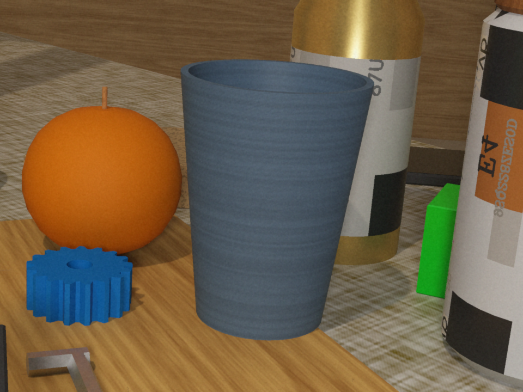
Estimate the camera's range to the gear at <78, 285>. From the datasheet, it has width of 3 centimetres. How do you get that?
Physical size ≈ 3.0 cm (given)
Endpoints: (26, 285), (131, 285)
Size in pixels = 131 - 26 = 105 px
Focal length ≈ 950 px
Distance from the camera = focal length · physical size / size in pixels = 950 · 3.0 / 105 = 27.1 cm
